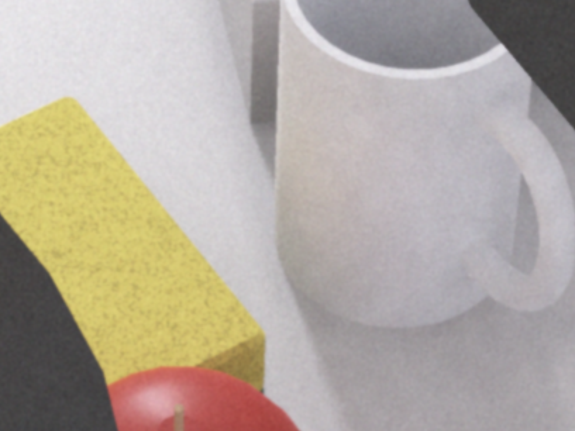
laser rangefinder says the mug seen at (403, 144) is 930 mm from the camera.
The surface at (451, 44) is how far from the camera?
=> 992 mm
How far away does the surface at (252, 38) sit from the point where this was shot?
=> 1008 mm
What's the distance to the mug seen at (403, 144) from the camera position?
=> 930 mm
